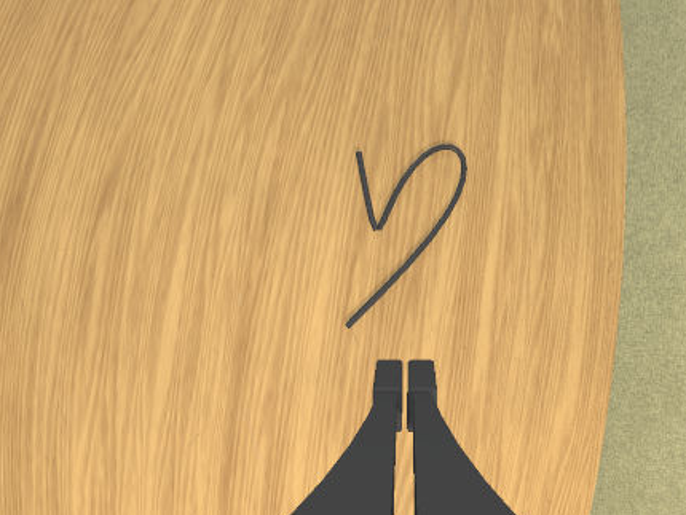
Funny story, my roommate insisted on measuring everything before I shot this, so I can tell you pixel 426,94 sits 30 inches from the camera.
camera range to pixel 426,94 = 30 inches
